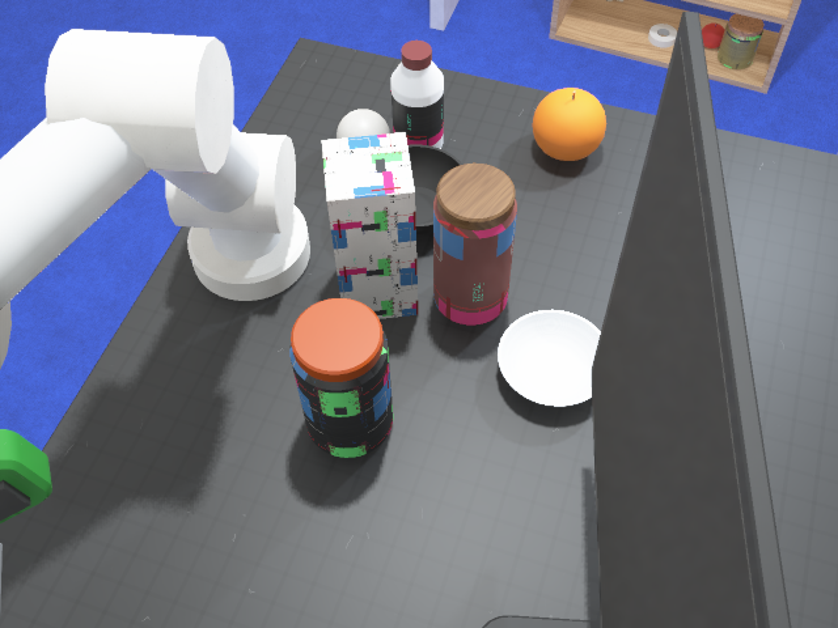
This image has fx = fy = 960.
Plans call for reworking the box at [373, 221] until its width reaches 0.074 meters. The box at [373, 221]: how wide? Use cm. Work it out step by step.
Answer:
Distance from the camera ≈ 79.6 cm
Opposite edges: (332, 231), (415, 223)
Apparent span = √((415 − 332)² + (231 − 223)²) = 83 px
True span = distance from the camera × apparent span / focal length = 79.6 × 83 / 960 = 6.9 cm
